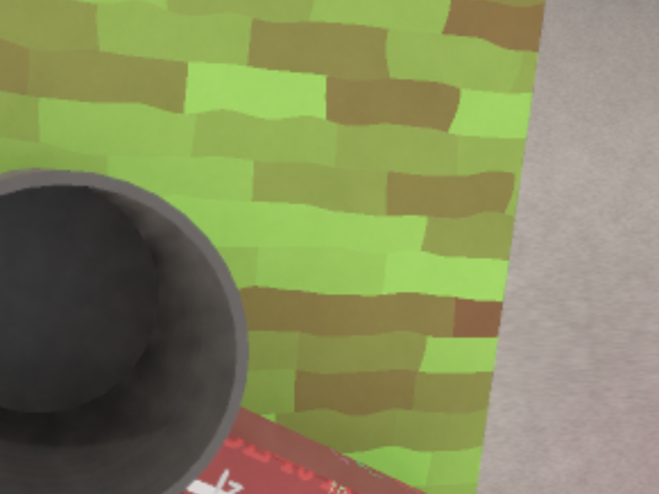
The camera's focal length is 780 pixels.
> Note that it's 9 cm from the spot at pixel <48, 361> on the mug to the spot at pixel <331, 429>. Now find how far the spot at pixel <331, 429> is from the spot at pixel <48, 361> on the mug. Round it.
9 cm, as you mentioned.
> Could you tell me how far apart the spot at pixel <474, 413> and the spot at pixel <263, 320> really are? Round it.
It comes to 8 cm.
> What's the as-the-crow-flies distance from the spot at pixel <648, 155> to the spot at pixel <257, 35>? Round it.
I get 112 cm.
